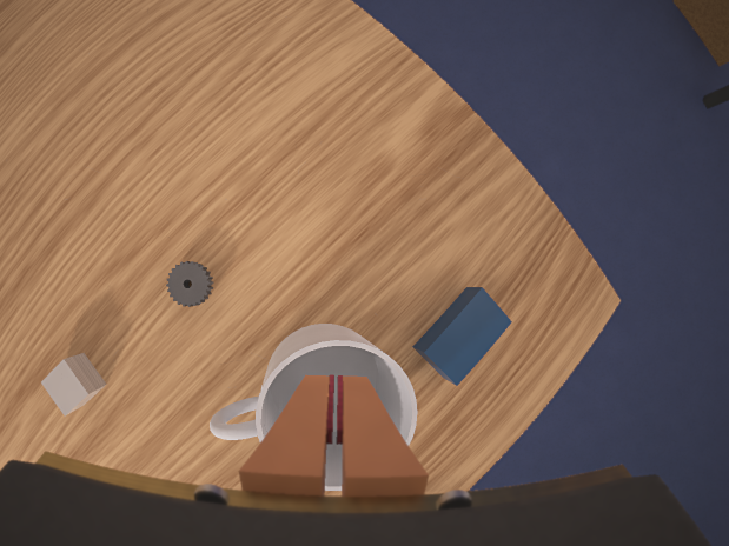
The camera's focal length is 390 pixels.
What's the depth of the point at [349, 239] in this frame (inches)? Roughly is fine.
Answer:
Around 12 inches
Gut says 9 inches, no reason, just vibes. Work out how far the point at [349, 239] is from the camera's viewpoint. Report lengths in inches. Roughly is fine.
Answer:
Around 12 inches
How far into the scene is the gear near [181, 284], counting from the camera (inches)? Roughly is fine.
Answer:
Around 11 inches
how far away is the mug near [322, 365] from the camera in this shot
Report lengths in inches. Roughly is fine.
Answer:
Around 12 inches
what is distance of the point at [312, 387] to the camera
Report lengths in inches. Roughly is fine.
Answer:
Around 4 inches
